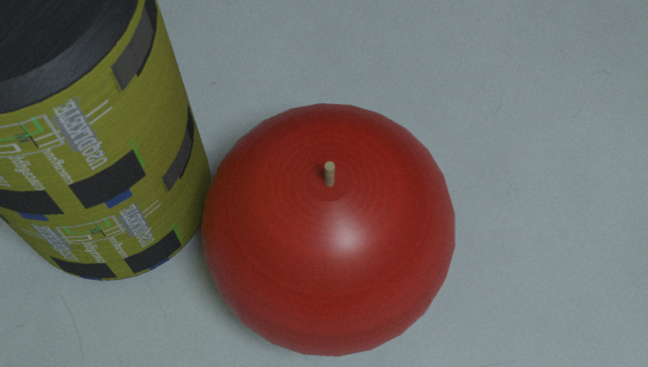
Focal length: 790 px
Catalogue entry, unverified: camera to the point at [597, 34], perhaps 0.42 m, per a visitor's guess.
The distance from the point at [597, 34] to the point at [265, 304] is 0.177 m.
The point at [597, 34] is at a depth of 0.303 m.
